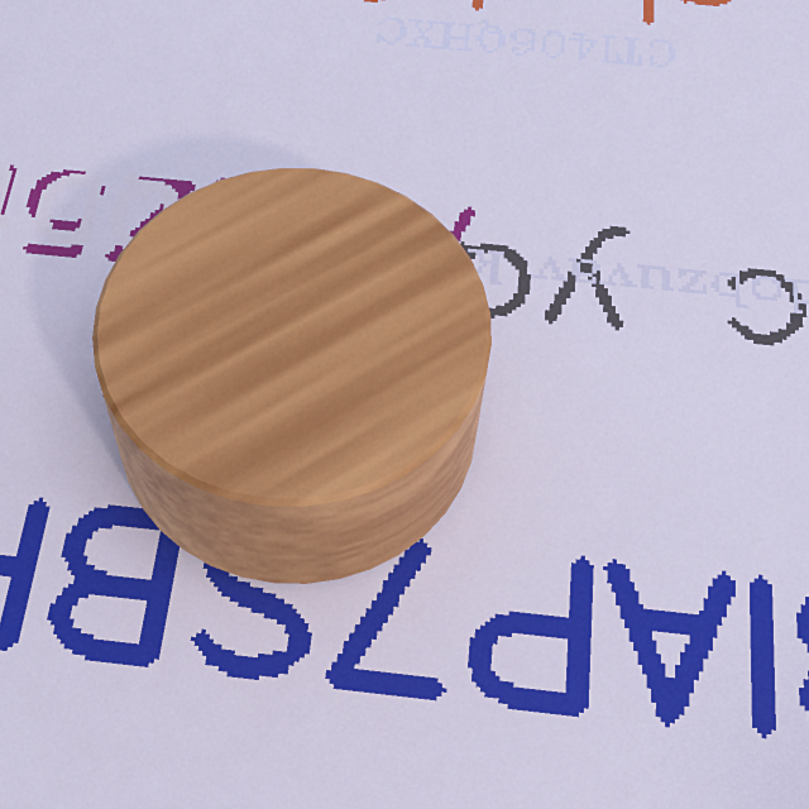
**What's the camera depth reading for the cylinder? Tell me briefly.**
20 cm or so.

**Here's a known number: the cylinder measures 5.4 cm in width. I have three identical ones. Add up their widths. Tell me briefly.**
Going by the figure you gave, it's 16.2 cm.

